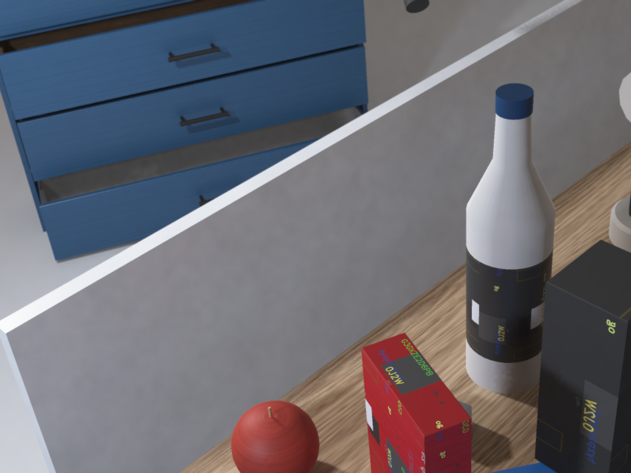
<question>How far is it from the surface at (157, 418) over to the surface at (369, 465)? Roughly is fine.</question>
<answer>Roughly 30 cm</answer>
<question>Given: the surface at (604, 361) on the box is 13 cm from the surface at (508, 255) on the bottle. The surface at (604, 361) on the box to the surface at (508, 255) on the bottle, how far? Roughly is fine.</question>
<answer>13 cm</answer>
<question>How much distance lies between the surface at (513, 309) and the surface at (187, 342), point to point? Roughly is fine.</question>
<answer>Roughly 36 cm</answer>
